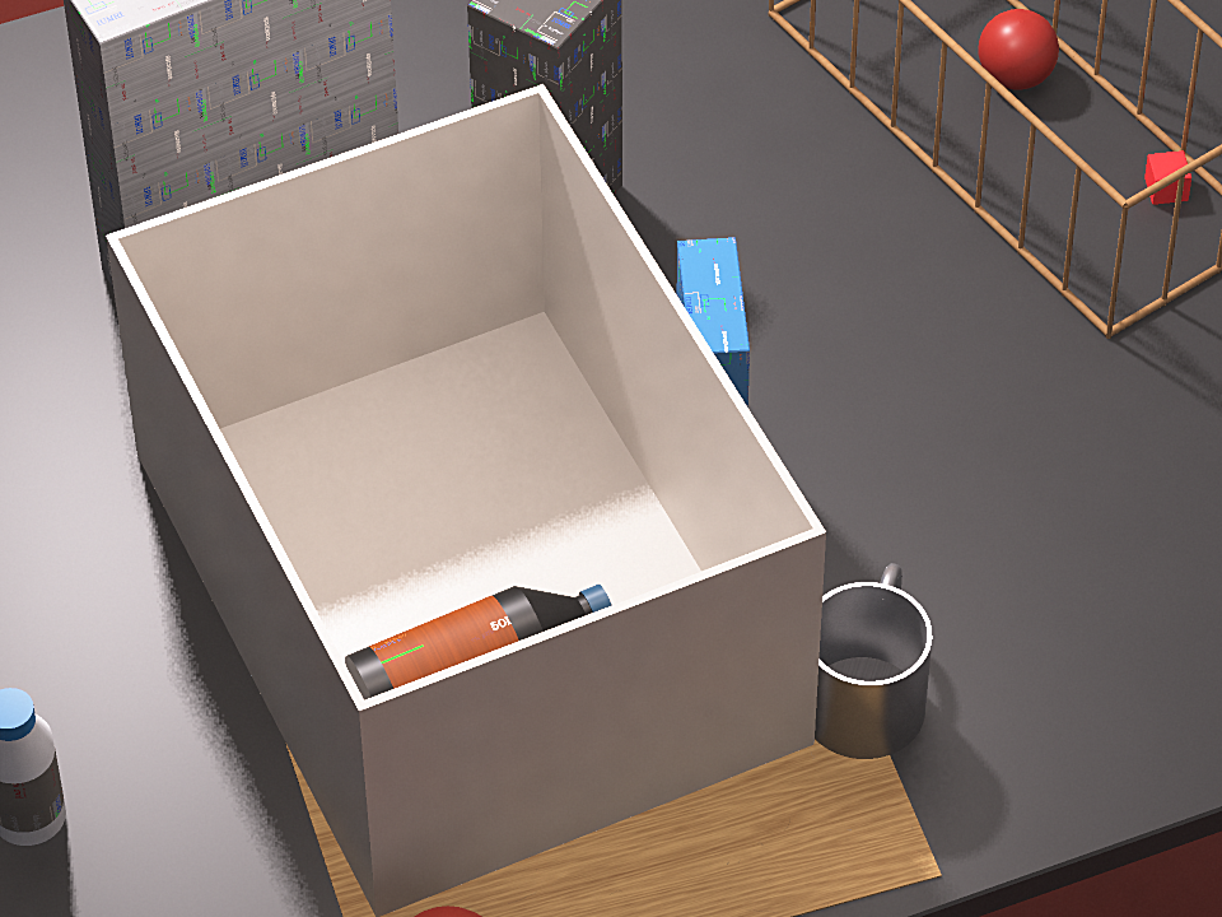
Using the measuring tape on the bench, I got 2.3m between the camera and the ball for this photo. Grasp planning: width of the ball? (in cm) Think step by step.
Distance ≈ 230.0 cm (from the question)
Endpoints: (991, 20), (1047, 76)
Size in the image = √((1047 − 991)² + (76 − 20)²) = 79 px
Focal length ≈ 4420 px
Physical size = distance × size in the image ÷ focal length = 230.0 × 79 ÷ 4420 = 4.1 cm
